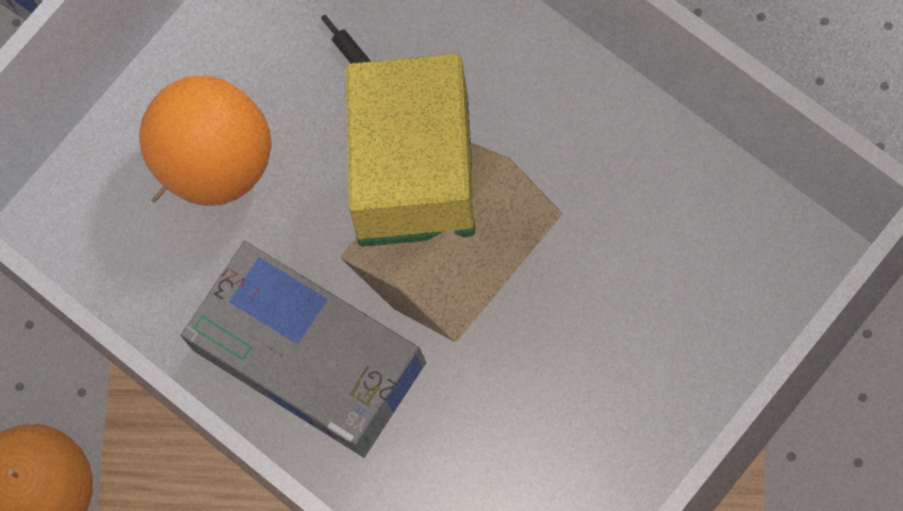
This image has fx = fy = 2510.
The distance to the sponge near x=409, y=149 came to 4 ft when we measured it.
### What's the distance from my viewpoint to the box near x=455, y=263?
4 ft.

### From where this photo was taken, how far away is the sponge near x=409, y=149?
4 ft.

